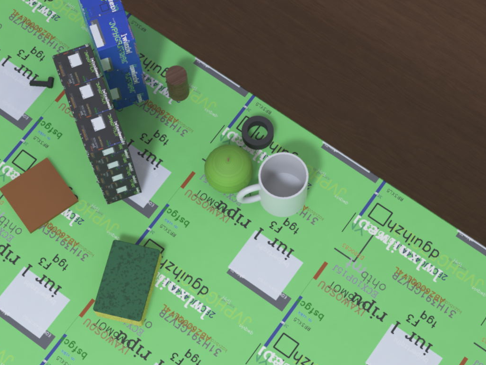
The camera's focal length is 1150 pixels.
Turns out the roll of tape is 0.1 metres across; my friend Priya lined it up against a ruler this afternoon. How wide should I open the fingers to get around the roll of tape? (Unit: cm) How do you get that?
Actual size ≈ 10.0 cm (given)
So the width is 10.0 cm.
